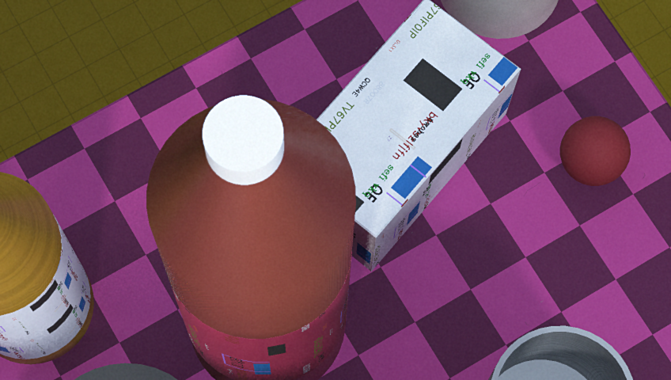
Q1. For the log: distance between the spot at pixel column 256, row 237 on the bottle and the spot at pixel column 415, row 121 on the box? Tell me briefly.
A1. roughly 24 cm

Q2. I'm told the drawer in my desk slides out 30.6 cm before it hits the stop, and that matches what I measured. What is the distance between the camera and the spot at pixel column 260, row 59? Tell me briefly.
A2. That's 92 cm.

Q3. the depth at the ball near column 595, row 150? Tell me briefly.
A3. I'd estimate 86.4 cm.

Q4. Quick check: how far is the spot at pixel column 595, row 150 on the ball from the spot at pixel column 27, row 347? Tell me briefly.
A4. Estimated: 32.8 cm.

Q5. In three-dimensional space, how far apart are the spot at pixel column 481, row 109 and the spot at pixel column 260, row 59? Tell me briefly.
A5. 15.3 cm or so.

